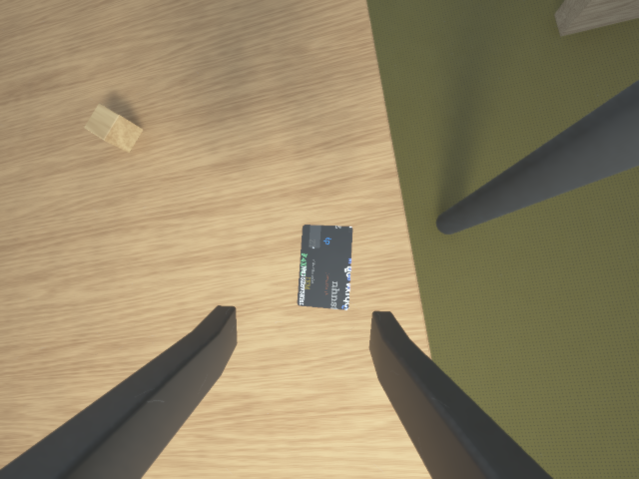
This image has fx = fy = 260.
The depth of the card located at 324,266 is 272 millimetres.
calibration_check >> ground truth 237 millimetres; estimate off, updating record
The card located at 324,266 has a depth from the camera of 237 millimetres.
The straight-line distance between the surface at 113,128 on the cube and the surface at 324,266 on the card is 250 millimetres.
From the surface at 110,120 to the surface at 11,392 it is 308 millimetres.
